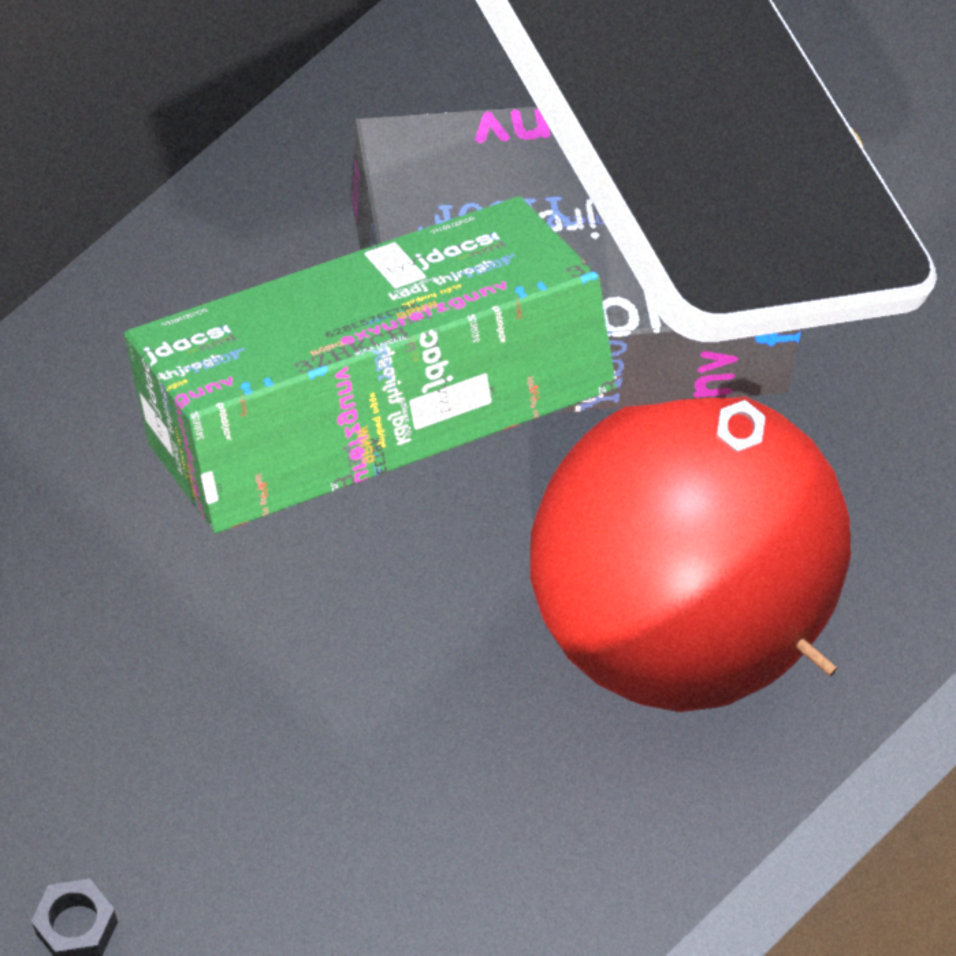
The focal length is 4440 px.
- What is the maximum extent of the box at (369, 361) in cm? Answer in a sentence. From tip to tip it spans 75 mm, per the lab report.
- Along its longest axis, the box at (369, 361) measures 7.5 cm.
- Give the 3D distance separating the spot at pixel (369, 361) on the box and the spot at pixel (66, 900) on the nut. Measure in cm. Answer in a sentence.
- The distance from the spot at pixel (369, 361) on the box to the spot at pixel (66, 900) on the nut is 12.7 cm.
